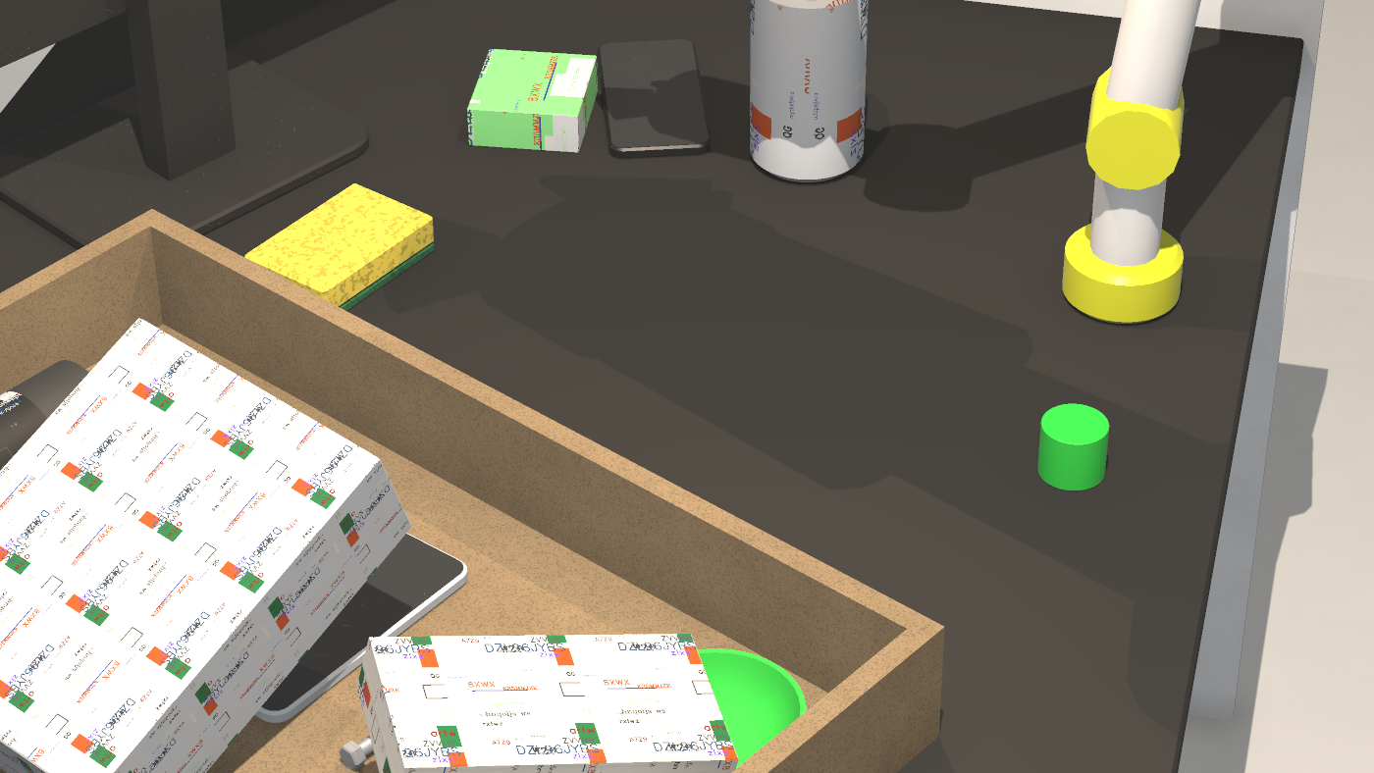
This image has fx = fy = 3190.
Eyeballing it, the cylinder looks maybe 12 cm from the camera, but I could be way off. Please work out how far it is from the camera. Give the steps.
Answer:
Real size ≈ 3.8 cm
Edge pixels: (1040, 444), (1106, 449)
Size in the image = √((1106 − 1040)² + (449 − 444)²) = 66 px
Distance from the camera = focal length × real size / size in the image = 3190 × 3.8 / 66 = 183.7 cm
